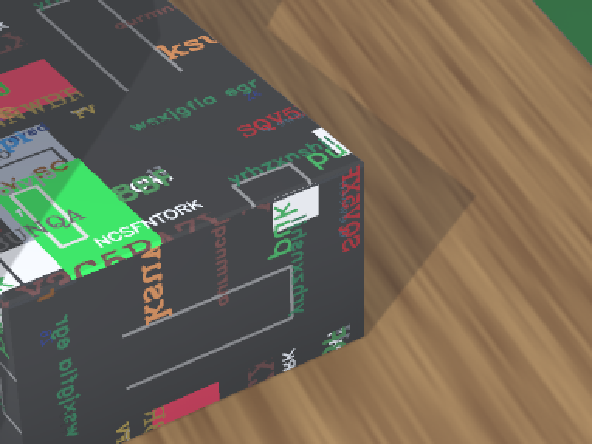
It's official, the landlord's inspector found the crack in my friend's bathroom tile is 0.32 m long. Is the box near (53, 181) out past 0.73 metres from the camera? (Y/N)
N
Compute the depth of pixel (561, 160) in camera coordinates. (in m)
Roughly 0.696 metres
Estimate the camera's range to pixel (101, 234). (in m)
Roughly 0.577 metres
